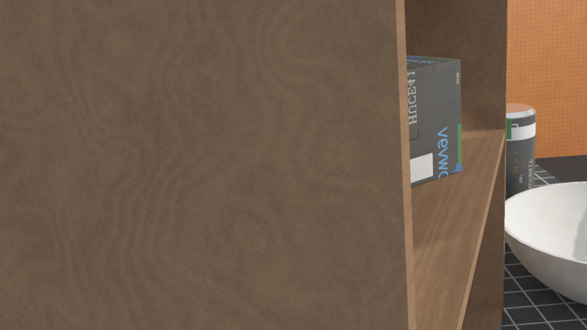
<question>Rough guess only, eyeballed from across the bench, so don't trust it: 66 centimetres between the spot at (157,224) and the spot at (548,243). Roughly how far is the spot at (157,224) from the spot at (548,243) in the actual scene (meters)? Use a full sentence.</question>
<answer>Going straight from the spot at (157,224) to the spot at (548,243) covers 0.525 m.</answer>
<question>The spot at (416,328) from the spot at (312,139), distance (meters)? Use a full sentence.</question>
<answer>The vector from the spot at (416,328) to the spot at (312,139) has a length of 0.12 m.</answer>
